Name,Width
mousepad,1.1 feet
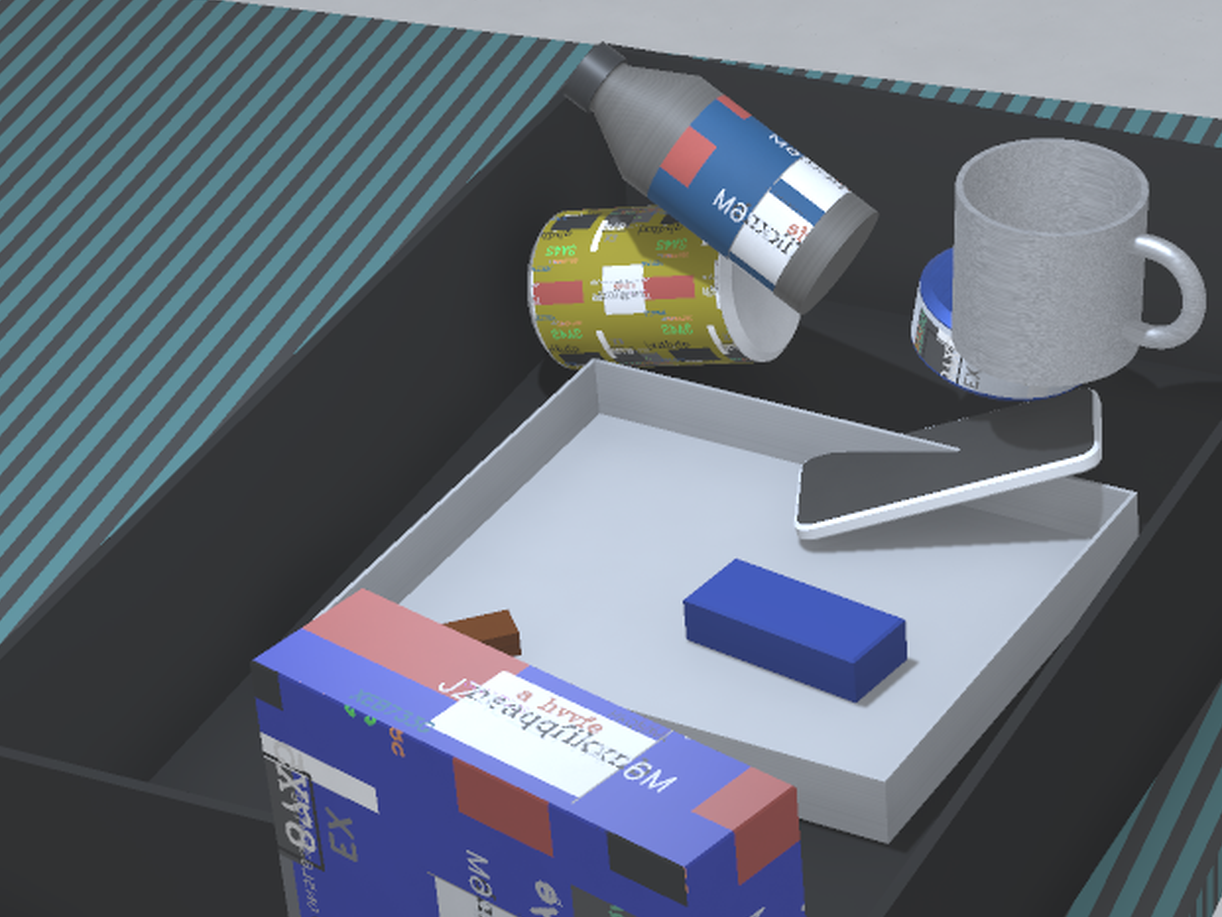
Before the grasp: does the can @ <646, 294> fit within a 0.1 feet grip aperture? No.
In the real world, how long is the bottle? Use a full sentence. Along its longest axis, the bottle measures 0.5 feet.
